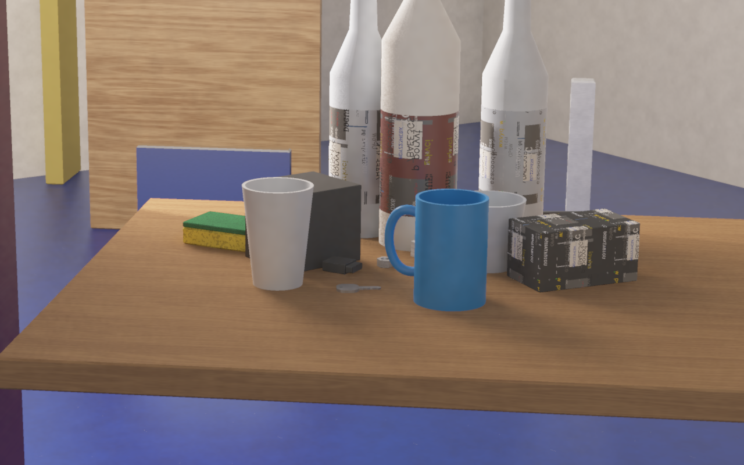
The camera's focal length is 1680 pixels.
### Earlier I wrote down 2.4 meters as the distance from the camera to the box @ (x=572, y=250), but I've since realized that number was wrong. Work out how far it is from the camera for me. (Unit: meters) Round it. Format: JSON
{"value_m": 1.7}

